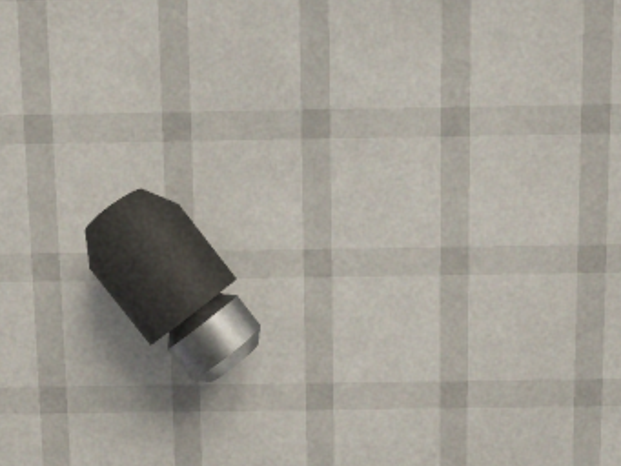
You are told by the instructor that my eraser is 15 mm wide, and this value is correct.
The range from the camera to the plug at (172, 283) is 130 mm.
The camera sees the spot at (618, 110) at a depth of 152 mm.
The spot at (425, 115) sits 152 mm from the camera.
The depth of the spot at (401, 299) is 153 mm.
